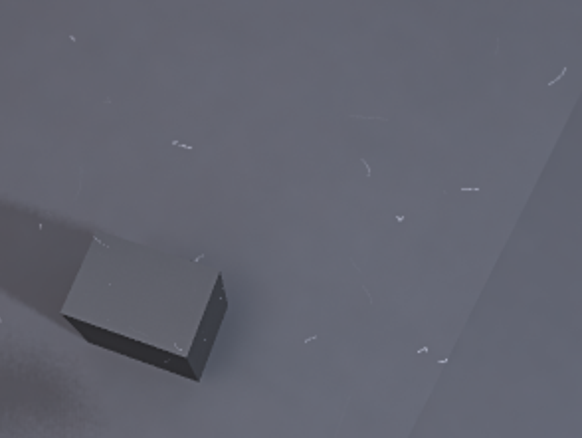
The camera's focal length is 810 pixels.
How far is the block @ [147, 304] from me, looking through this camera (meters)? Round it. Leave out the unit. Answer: 0.22
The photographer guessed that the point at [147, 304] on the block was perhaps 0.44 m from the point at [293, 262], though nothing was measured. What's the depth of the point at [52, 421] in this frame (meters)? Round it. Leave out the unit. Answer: 0.25
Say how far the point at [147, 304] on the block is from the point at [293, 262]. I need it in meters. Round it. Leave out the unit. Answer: 0.06
